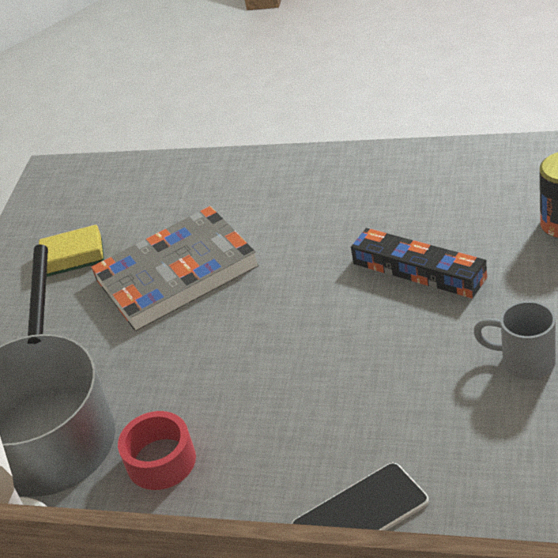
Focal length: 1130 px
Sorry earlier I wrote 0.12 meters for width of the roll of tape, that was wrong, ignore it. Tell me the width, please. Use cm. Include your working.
Distance ≈ 147.8 cm
Edges: (123, 462), (190, 438)
Size in pixels = √((190 − 123)² + (462 − 438)²) = 71 px
Actual size = distance × size in pixels ÷ focal length = 147.8 × 71 ÷ 1130 = 9.3 cm
